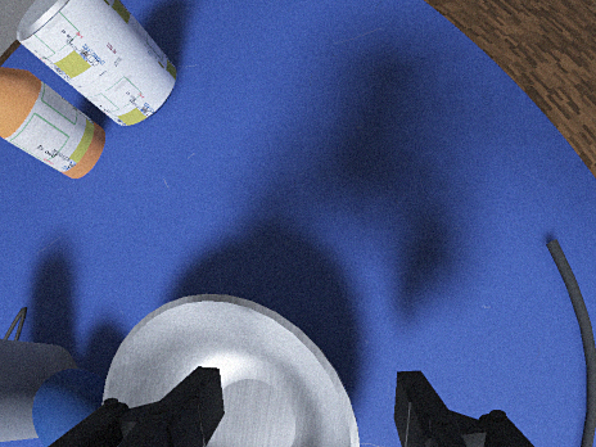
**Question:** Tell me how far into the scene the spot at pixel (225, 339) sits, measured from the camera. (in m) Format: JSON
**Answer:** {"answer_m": 0.174}

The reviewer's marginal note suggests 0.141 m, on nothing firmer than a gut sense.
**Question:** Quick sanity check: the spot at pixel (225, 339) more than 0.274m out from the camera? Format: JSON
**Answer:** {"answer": false}

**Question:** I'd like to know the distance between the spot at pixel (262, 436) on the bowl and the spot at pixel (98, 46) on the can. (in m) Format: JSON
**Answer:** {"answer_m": 0.247}

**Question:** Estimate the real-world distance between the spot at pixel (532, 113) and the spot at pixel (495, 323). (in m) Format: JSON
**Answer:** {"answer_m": 0.127}

